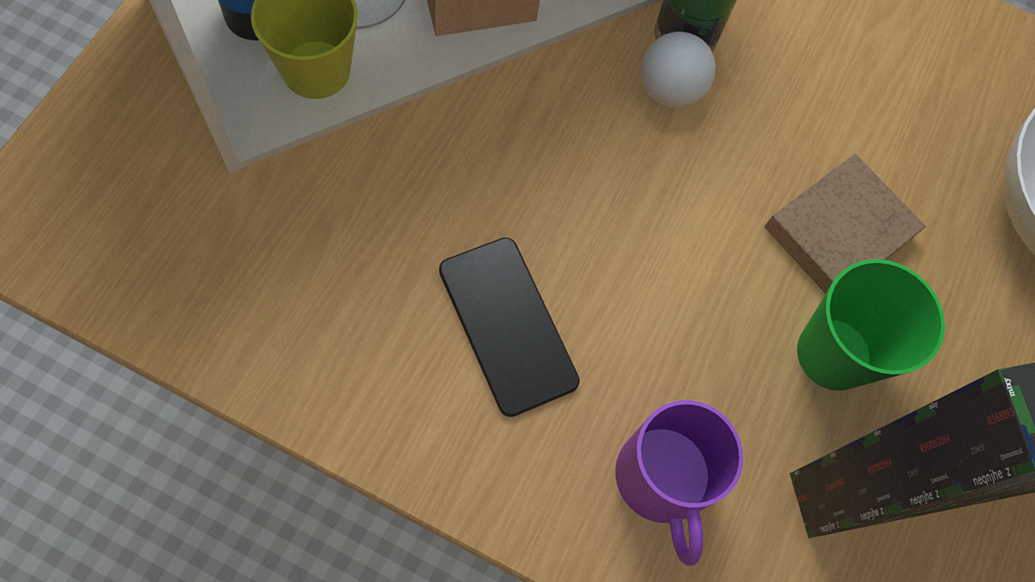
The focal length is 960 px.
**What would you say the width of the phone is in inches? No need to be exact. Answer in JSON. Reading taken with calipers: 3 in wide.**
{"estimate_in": 3}

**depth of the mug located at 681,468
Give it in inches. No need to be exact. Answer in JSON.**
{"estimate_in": 33}

